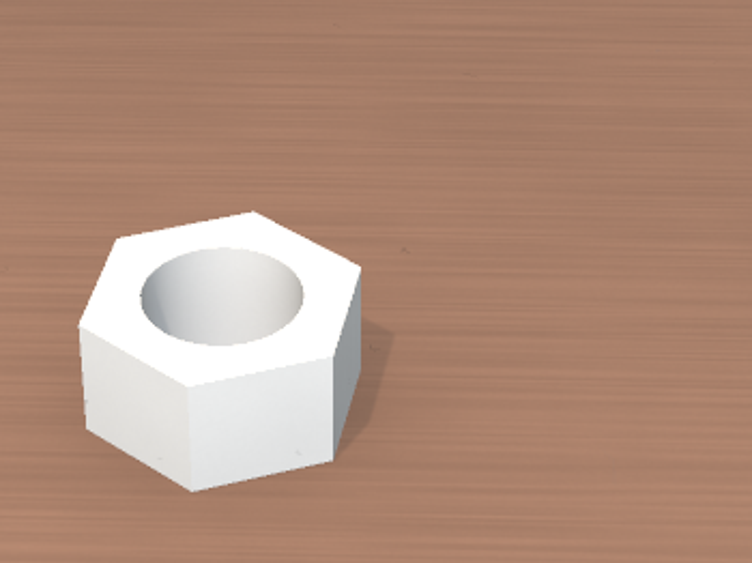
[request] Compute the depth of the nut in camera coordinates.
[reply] roughly 38.9 cm
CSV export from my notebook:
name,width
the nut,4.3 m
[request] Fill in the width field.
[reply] About 4.3 cm, going by the photo. Is 4.3 m a typo?
